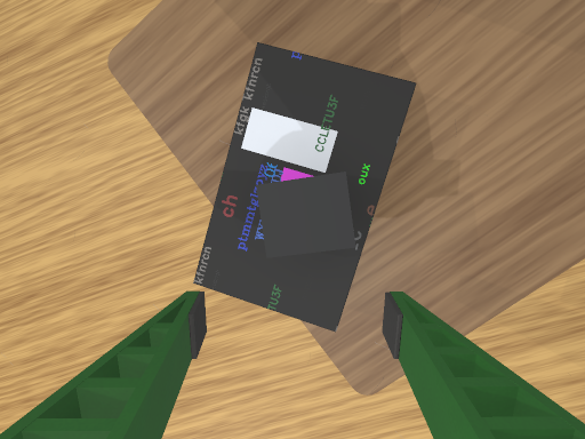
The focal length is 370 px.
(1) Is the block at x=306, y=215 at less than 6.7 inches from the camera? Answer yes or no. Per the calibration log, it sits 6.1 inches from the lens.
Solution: Yes
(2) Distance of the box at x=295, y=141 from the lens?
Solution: It's 7.6 inches away.
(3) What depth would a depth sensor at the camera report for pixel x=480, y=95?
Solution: 8.7 inches from the camera.
